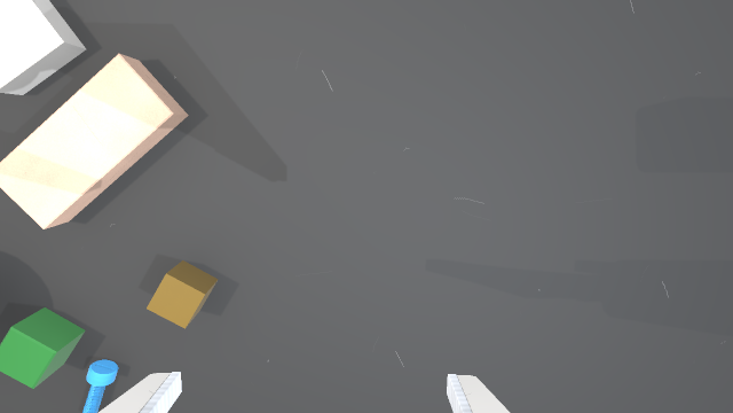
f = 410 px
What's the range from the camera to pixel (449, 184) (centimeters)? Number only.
24.5

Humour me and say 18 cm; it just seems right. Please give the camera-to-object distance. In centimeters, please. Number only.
24.5

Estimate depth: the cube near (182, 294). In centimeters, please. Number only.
22.4

